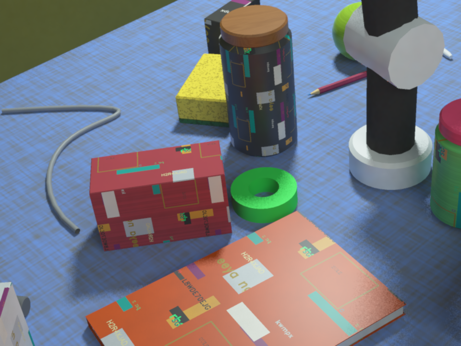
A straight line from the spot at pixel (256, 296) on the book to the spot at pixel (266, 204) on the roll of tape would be 4.7 inches long.
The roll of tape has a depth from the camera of 31.5 inches.
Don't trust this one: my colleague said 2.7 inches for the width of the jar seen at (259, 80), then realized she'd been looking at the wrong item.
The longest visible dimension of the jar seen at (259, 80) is 6.5 inches.
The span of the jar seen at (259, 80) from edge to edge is 2.9 inches.
